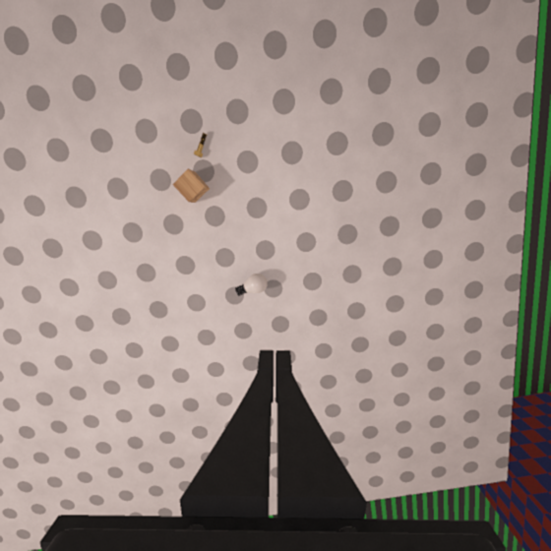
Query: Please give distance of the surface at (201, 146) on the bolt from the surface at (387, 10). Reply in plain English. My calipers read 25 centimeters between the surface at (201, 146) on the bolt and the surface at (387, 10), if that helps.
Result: From the surface at (201, 146) on the bolt to the surface at (387, 10) it is 25 centimeters.
